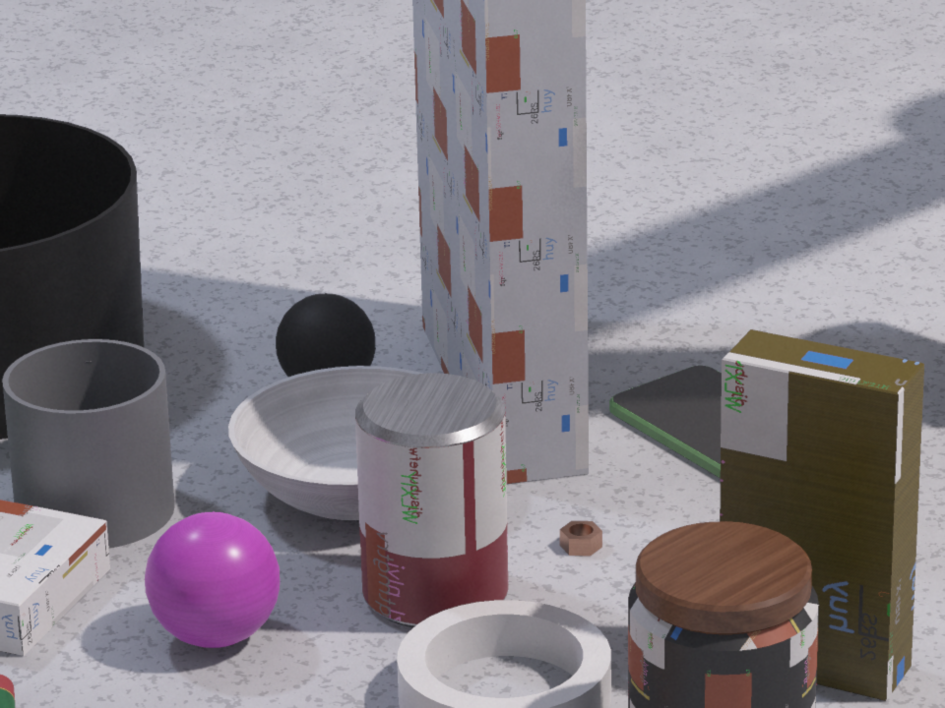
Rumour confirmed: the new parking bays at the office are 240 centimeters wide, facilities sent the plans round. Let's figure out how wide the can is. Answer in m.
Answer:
0.07
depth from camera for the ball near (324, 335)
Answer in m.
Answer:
1.89
